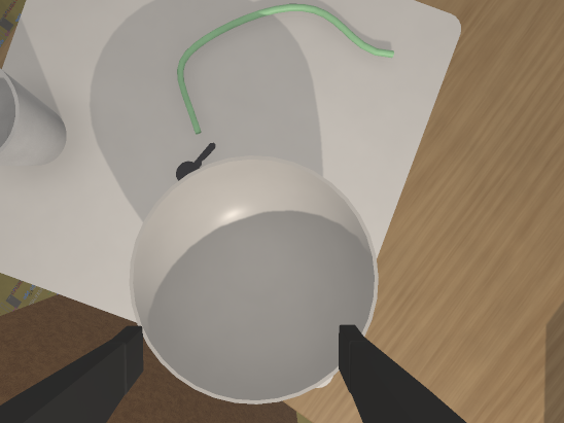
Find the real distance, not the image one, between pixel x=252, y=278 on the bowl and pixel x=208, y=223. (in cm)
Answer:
about 7.2 centimetres
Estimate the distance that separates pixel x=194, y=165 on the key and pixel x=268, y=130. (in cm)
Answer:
about 8.5 centimetres
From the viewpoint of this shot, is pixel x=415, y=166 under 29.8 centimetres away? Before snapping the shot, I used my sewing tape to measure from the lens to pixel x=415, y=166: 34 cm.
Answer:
no
